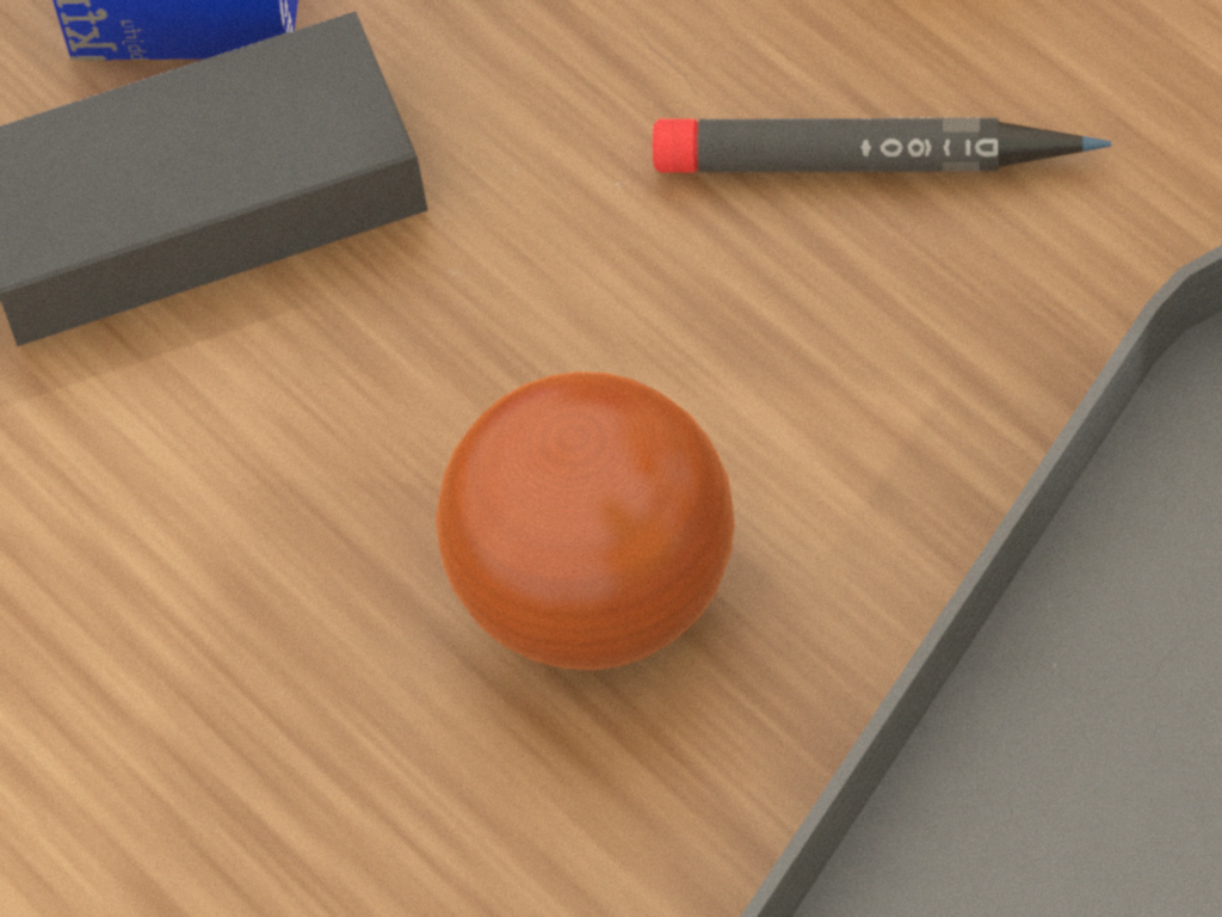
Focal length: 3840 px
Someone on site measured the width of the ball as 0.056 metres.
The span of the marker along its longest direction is 0.096 metres.
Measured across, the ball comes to 0.056 metres.
